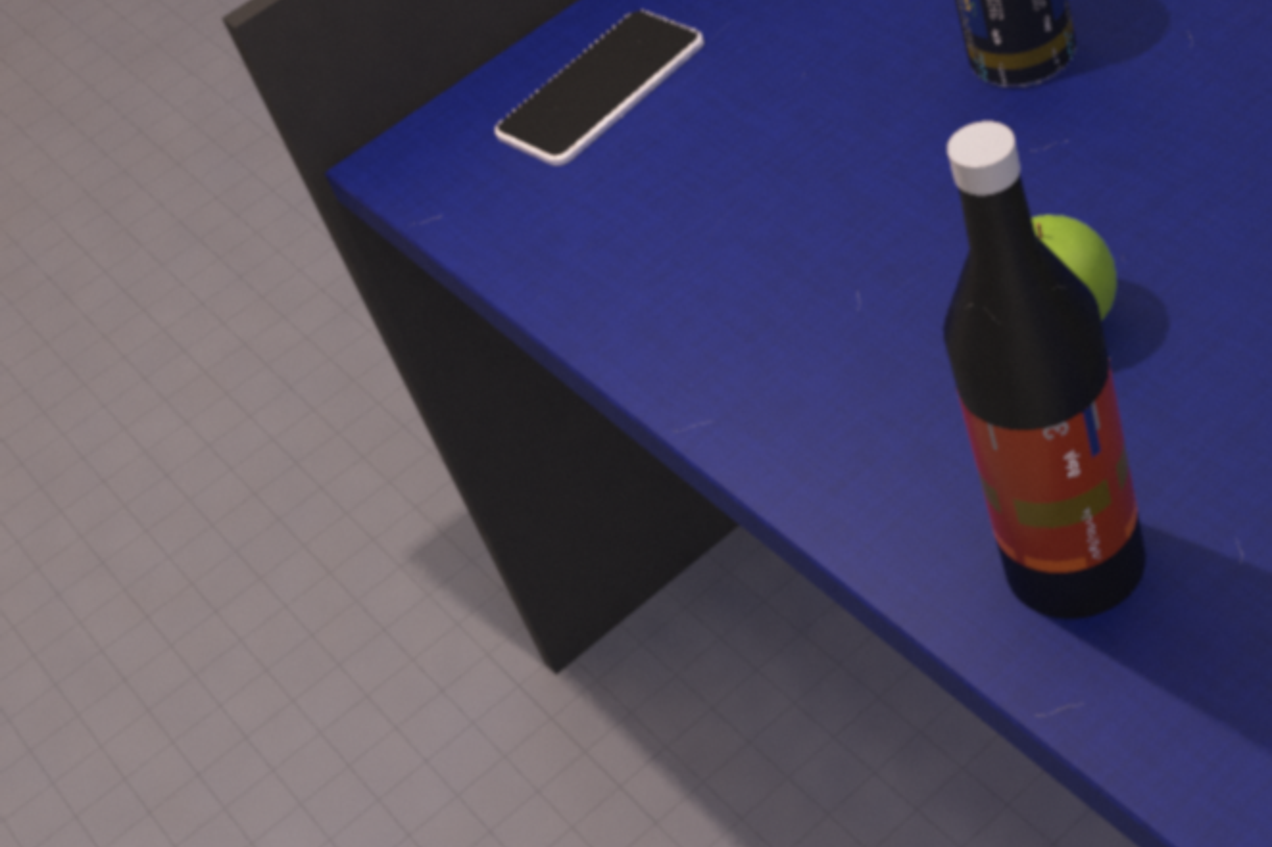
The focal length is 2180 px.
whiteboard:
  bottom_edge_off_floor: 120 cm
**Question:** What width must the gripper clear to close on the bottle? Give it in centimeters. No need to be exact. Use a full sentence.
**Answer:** The bottle measures 7 cm across.

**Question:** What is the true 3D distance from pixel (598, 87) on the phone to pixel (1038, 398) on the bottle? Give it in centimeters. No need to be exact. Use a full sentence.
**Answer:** The segment joining pixel (598, 87) on the phone and pixel (1038, 398) on the bottle has a length of 62 cm.

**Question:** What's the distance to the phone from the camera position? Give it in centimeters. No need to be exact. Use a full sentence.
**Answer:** The range from the camera to the phone is 157 cm.

